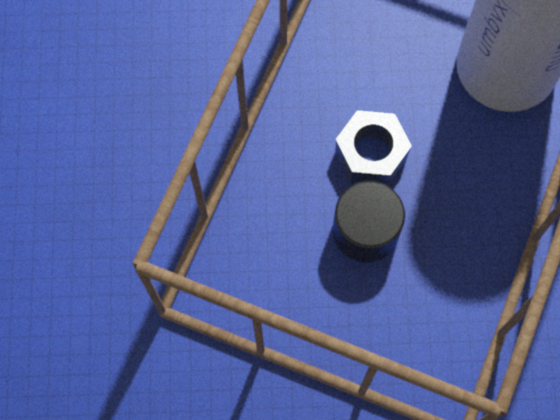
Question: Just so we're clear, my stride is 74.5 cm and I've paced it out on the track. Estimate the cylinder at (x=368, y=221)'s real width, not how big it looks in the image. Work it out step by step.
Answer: Distance from the camera ≈ 48.1 cm
Opposite edges: (334, 215), (402, 228)
Size in the image = sqrt((402 - 334)^2 + (228 - 215)^2) = 69 px
Focal length ≈ 1020 px
Real size = distance from the camera * size in the image / focal length = 48.1 * 69 / 1020 = 3.3 cm
